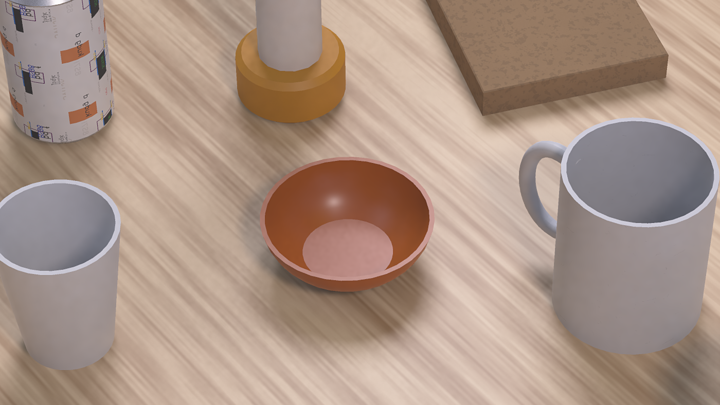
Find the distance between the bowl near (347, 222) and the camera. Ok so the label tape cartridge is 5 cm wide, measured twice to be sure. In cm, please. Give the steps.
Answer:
True span: about 10.4 cm
Endpoints: (259, 224), (433, 224)
Span in the image = 433 - 259 = 174 px
Focal length: about 2300 px
Distance from the camera = focal length * true span / span in the image = 2300 * 10.4 / 174 = 137.5 cm
